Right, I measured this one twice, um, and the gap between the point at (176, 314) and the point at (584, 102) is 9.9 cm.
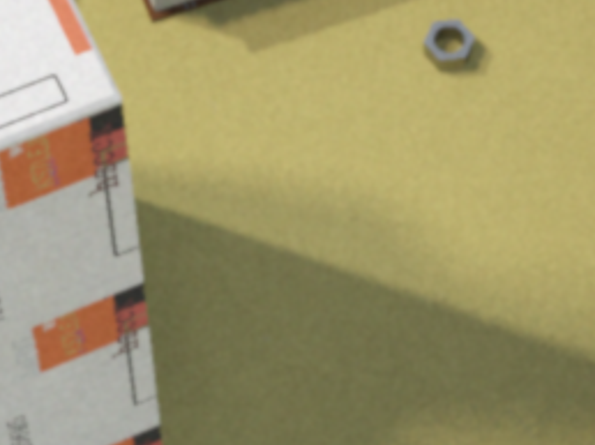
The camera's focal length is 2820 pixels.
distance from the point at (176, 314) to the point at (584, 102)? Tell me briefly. 9.9 cm, going by the figure you gave.
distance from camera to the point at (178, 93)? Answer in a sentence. That's 59.9 cm.
